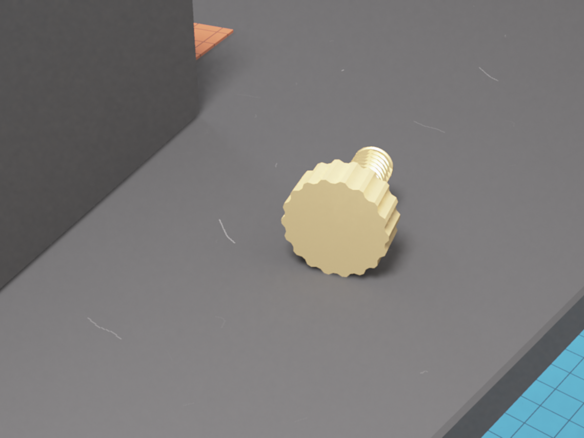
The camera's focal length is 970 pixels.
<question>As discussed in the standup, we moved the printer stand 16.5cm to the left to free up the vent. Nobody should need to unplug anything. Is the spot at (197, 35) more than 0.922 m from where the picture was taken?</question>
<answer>no</answer>
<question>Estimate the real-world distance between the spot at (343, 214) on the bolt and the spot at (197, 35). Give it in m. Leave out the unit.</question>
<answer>0.289</answer>
